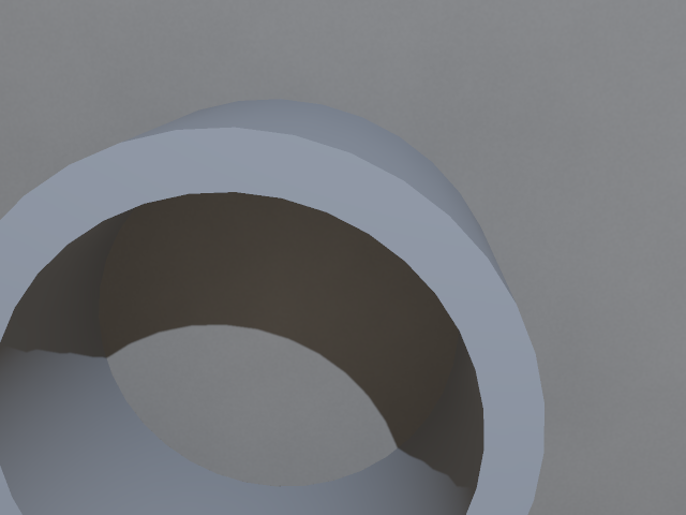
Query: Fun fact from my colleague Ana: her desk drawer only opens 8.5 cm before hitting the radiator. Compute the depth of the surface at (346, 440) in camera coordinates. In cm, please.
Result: 17.7 cm
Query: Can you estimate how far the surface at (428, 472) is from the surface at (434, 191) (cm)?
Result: 5.9 cm
